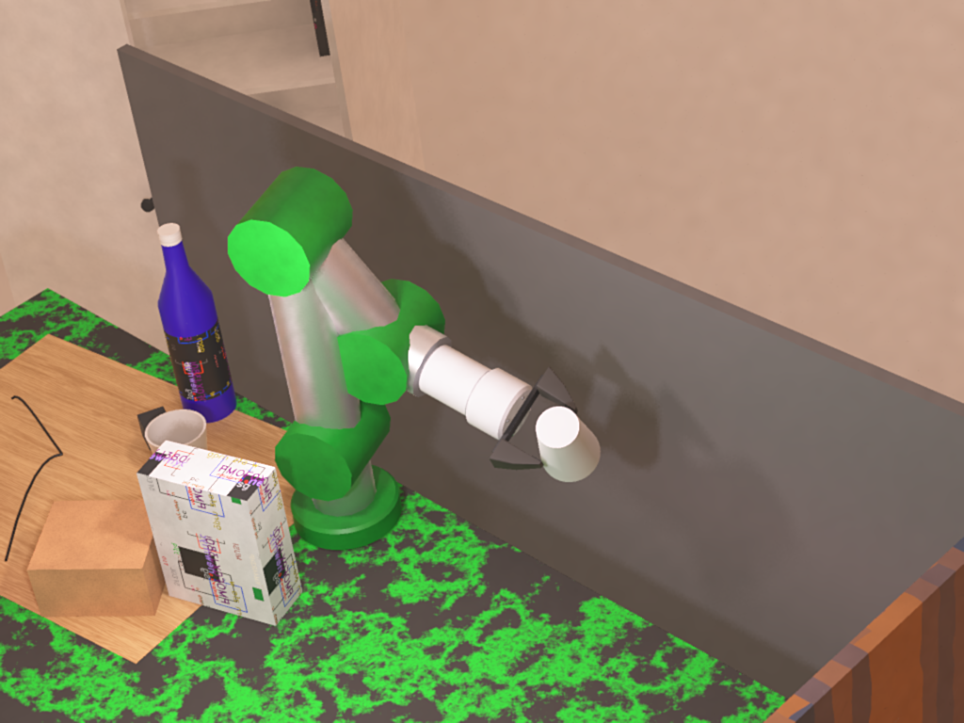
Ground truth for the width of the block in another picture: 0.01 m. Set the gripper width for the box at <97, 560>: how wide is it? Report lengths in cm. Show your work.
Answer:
Depth ≈ 281.4 cm
Edges: (31, 559), (158, 557)
Apparent size = √((158 - 31)² + (559 - 557)²) = 127 px
Focal length ≈ 2240 px
True size = depth · apparent size / focal length = 281.4 · 127 / 2240 = 16.0 cm
